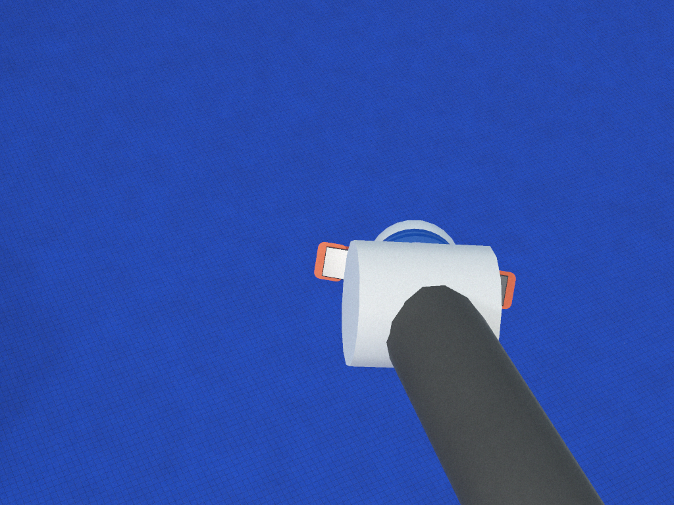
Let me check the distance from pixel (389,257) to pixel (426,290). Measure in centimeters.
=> 2.2 cm
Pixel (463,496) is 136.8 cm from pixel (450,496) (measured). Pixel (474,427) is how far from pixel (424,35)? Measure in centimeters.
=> 218 cm
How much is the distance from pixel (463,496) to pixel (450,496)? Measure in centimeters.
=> 136.8 cm
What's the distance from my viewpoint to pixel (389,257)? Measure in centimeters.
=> 43.7 cm
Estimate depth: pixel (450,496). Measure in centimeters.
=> 168.6 cm
